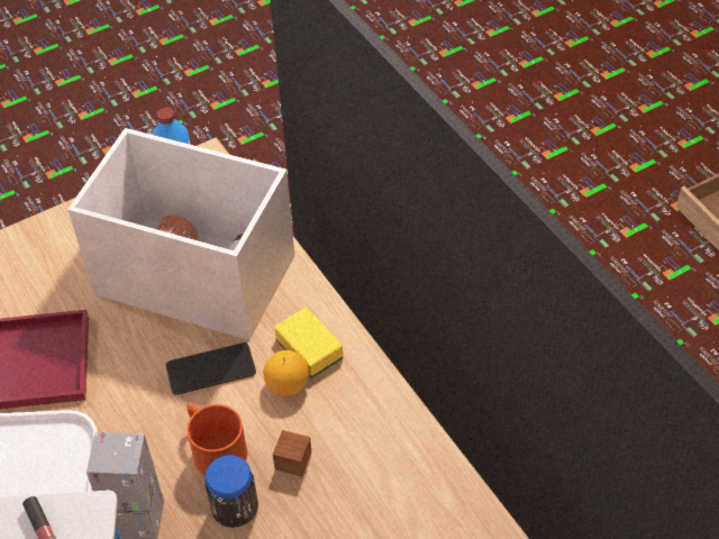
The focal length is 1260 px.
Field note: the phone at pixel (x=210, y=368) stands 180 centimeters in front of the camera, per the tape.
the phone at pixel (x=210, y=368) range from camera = 180 centimeters
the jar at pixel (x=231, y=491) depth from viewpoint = 158 centimeters
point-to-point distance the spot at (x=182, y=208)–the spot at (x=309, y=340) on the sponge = 32 centimeters
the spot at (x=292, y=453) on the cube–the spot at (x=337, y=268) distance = 65 centimeters
